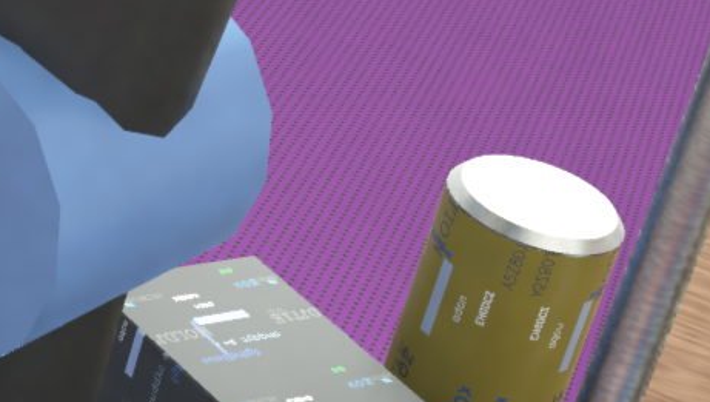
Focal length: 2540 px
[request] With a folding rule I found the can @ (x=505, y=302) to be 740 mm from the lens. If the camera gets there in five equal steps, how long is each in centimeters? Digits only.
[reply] 14.8
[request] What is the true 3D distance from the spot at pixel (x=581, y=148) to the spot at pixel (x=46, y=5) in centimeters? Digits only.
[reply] 251.9
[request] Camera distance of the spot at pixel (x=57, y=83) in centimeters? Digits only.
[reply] 55.4
